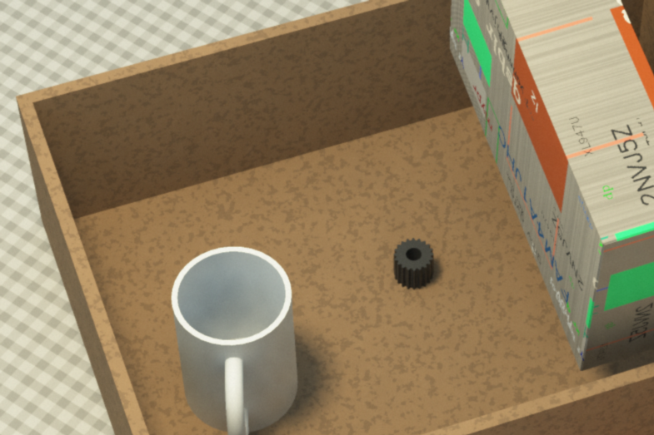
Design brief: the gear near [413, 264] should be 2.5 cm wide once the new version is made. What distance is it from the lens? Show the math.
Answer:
Physical span ≈ 2.3 cm
Opposite edges: (394, 264), (433, 264)
Apparent span = 433 - 394 = 39 px
Focal length ≈ 2400 px
Depth = focal length * physical span / apparent span = 2400 * 2.3 / 39 = 141.5 cm
